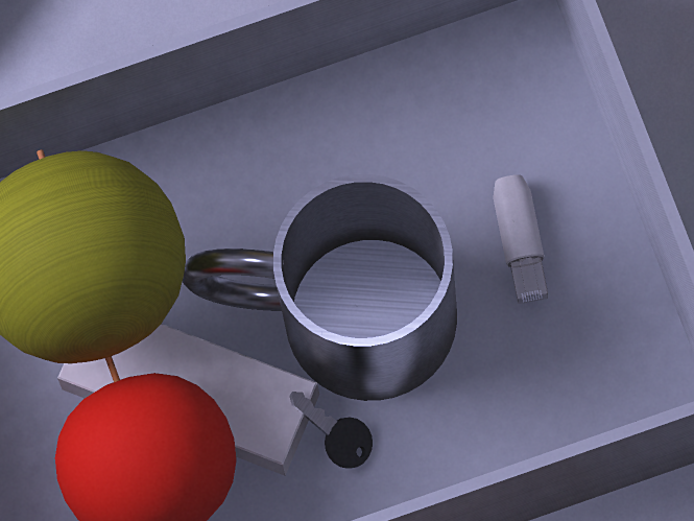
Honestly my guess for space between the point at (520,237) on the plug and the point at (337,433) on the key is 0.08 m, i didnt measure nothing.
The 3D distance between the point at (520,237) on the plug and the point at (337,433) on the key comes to 0.1 m.
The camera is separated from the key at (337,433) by 1.6 m.
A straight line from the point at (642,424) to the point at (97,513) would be 0.2 m long.
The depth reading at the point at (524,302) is 1.62 m.
